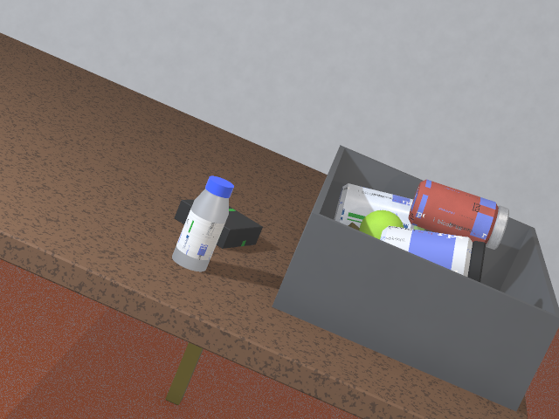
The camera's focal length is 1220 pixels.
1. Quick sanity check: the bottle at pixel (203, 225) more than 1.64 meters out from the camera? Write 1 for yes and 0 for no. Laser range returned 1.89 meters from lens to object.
1
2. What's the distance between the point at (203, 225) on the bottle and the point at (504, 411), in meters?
0.54 meters
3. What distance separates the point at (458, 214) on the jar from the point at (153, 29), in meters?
4.68 meters
